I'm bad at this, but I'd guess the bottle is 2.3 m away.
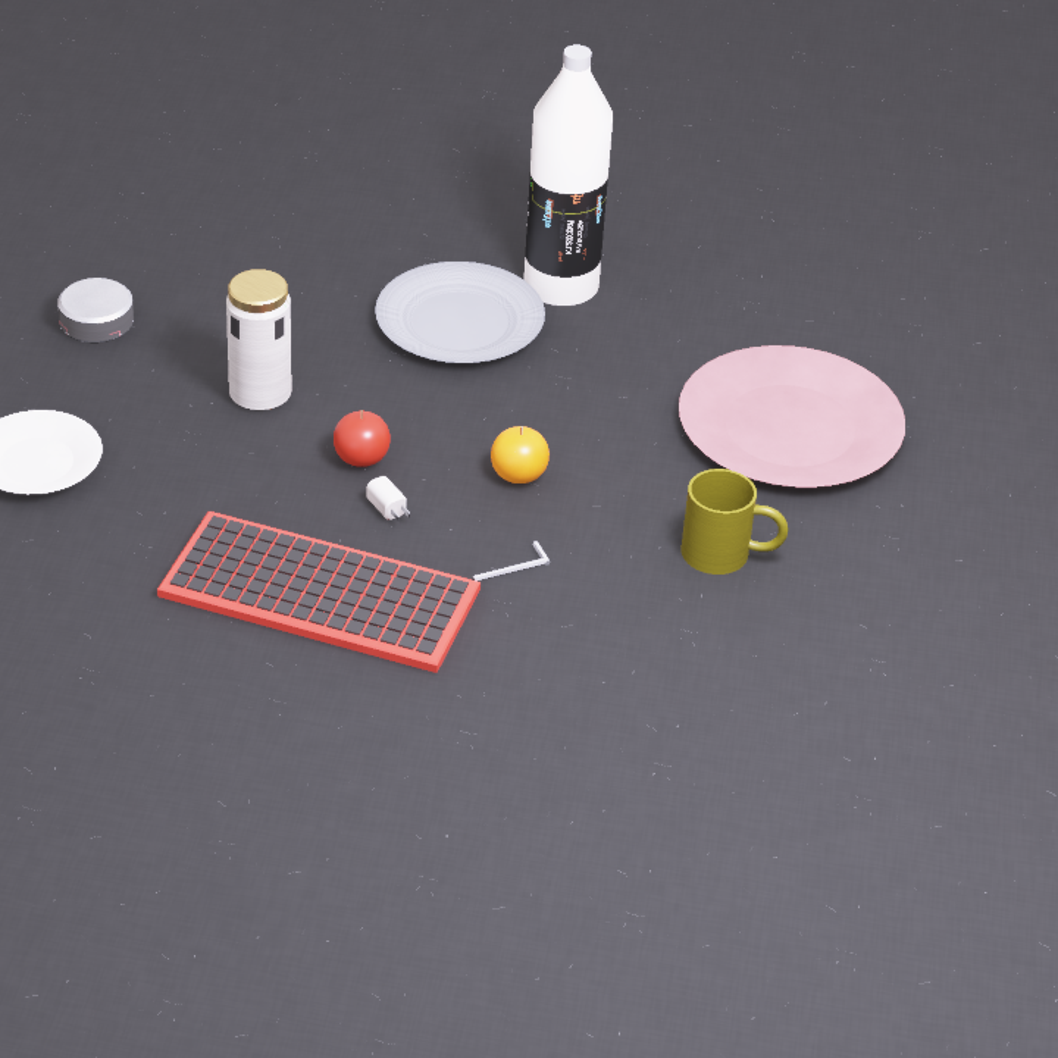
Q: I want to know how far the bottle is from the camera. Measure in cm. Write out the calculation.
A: Real size ≈ 8.5 cm
Endpoints: (530, 172), (607, 178)
Apparent size = √((607 - 530)² + (178 - 172)²) = 77 px
Focal length ≈ 2630 px
Distance = focal length · real size / apparent size = 2630 · 8.5 / 77 = 290.3 cm
